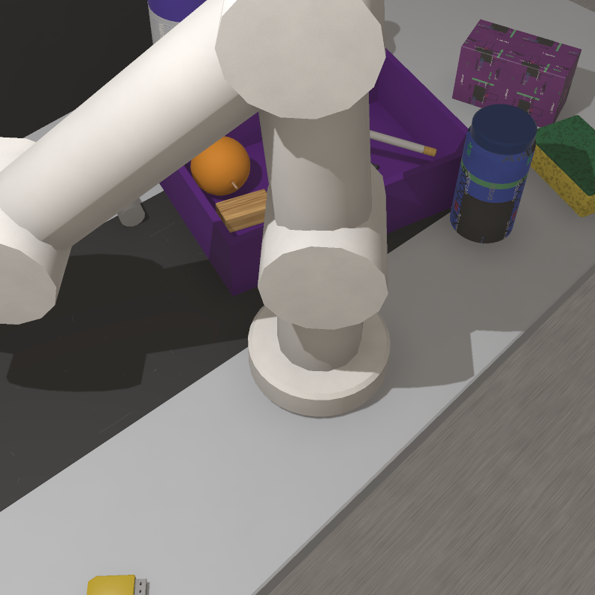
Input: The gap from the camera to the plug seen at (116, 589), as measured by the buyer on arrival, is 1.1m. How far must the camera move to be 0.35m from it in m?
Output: 0.75m
